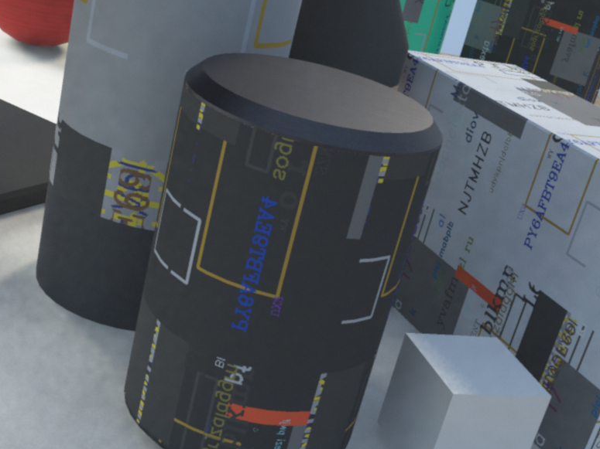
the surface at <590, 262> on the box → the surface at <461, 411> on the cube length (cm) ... 7
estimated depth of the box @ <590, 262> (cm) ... 32.1
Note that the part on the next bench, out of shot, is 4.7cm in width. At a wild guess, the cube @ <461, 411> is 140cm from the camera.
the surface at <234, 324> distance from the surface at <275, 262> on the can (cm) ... 2.2
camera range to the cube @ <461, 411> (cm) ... 29.2
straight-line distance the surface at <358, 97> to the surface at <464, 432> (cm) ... 10.7
